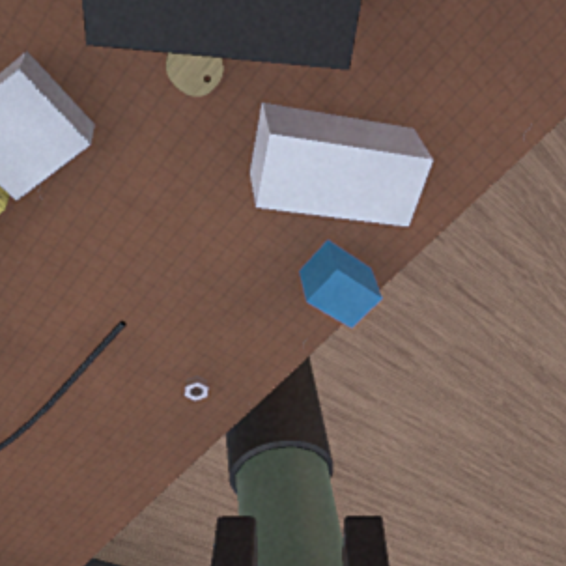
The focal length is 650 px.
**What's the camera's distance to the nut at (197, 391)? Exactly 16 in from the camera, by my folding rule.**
The stated value is 16 in.

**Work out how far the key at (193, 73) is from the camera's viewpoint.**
11.6 in.

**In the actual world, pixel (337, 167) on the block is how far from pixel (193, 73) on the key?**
2.9 in

